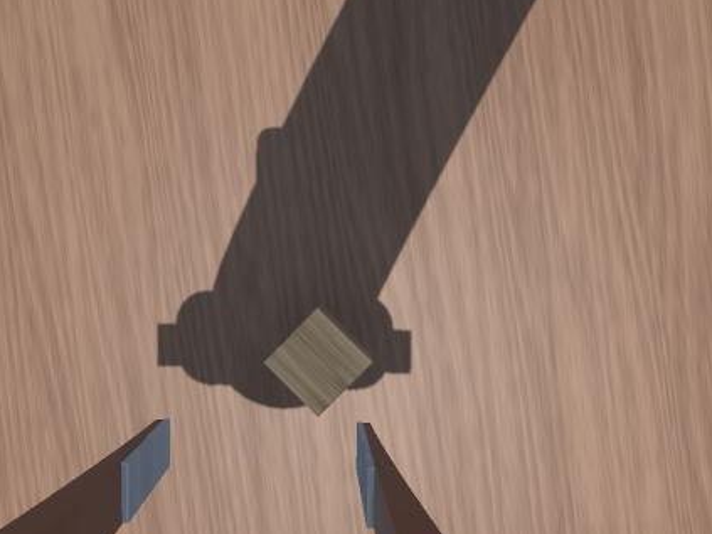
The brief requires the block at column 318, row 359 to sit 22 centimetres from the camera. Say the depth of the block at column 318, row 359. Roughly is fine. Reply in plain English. It's 19 centimetres away.
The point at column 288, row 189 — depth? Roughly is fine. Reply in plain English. Its depth is about 22 centimetres.
